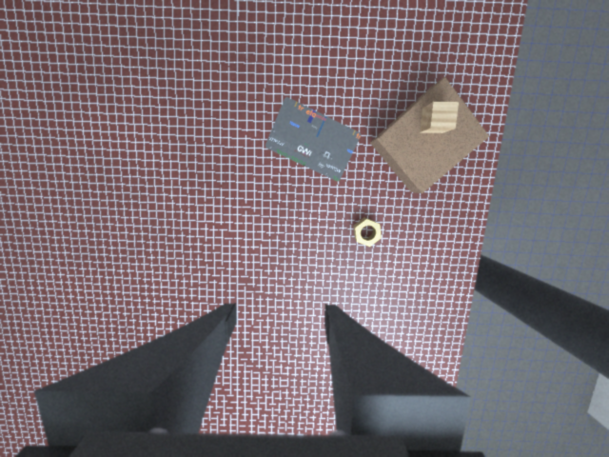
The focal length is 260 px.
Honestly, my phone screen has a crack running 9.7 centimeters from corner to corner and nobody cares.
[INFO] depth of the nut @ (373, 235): 27.9 centimeters.
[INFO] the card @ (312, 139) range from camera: 26.7 centimeters.
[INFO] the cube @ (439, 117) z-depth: 21.6 centimeters.
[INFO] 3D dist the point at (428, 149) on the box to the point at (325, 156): 9.8 centimeters.
